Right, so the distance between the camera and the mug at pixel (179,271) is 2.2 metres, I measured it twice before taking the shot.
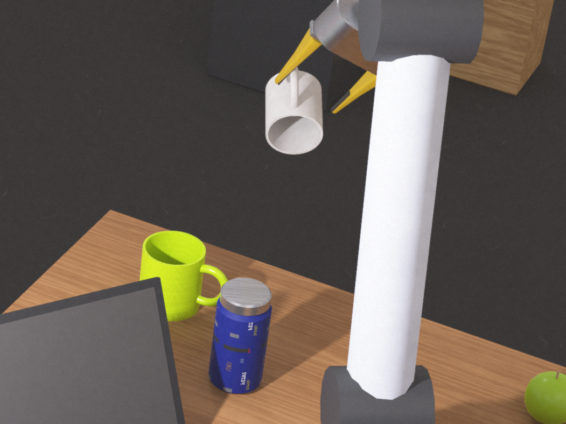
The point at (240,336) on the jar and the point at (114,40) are 2.4 metres apart.
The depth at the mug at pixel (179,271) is 2.2 metres.
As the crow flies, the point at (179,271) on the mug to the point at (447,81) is 0.5 metres.
